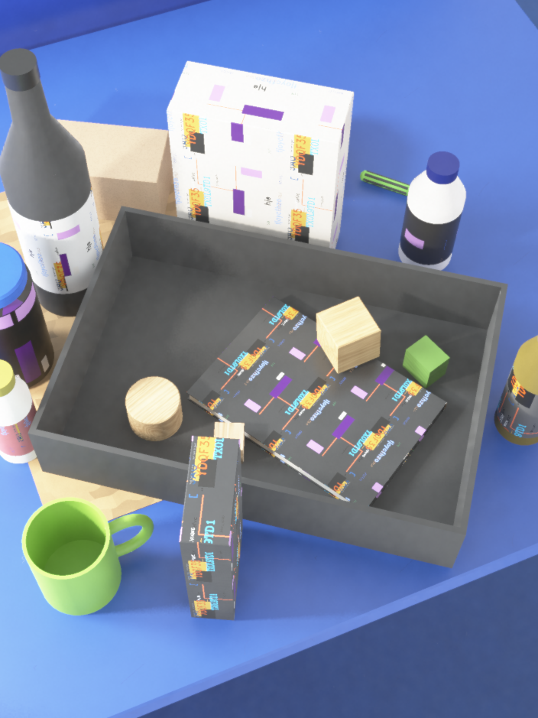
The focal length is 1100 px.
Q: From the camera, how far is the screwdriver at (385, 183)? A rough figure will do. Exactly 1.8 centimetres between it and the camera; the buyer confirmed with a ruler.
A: It looks closer to 118 centimetres, so I'd double-check that 1.8 centimetres.
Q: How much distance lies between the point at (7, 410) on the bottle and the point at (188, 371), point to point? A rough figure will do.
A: Just about 20 centimetres.
